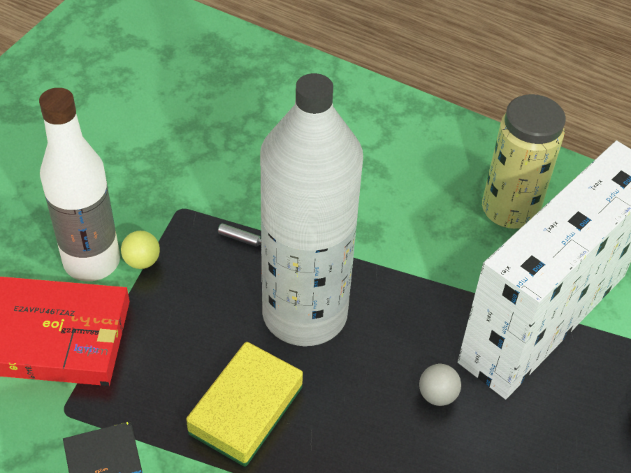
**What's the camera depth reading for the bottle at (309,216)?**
88.8 cm

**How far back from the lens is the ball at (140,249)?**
106.9 cm

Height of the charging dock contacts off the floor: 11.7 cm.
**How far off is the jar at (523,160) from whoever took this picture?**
105.9 cm

